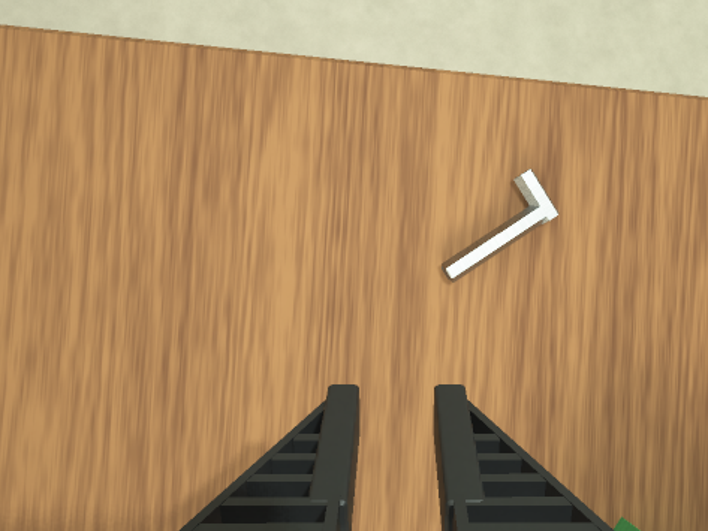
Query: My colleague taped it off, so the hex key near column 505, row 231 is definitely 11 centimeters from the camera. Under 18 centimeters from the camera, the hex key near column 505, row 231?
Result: yes
